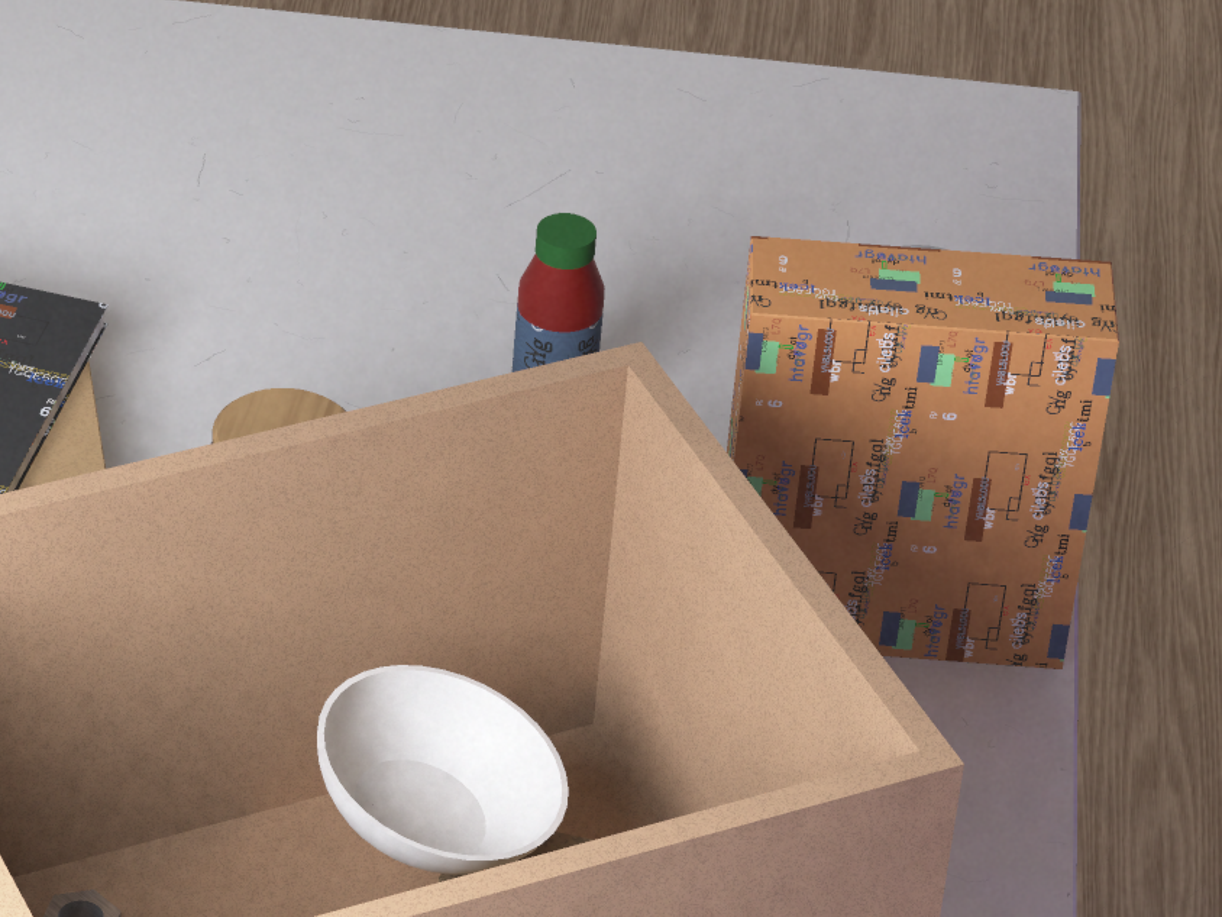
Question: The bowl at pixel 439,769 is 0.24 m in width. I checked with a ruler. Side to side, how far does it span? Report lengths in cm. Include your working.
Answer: Real span = 24.0 cm (as stated)
No estimate is needed, so the answer is 24.0 cm.
